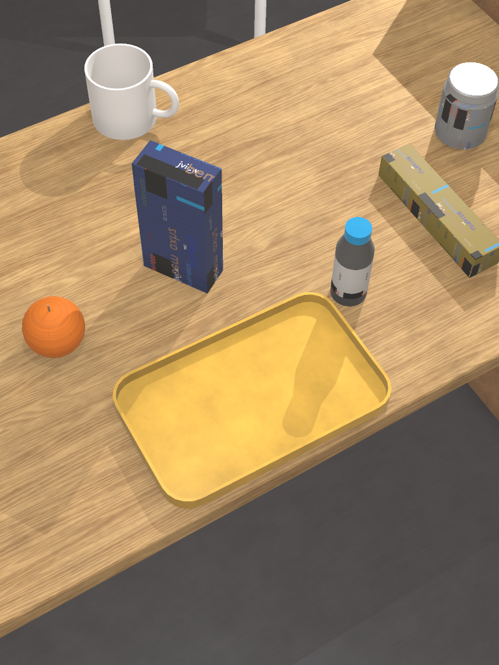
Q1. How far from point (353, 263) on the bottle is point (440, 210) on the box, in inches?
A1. 6.8 inches

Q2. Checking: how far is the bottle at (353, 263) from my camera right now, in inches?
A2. 45.2 inches

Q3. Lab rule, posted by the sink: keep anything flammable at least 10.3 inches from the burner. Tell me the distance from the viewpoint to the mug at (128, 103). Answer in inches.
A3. 51.6 inches

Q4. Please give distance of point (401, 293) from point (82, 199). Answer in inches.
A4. 16.7 inches

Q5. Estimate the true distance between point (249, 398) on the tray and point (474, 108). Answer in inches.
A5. 19 inches

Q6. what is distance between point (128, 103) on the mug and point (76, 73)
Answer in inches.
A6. 52.5 inches

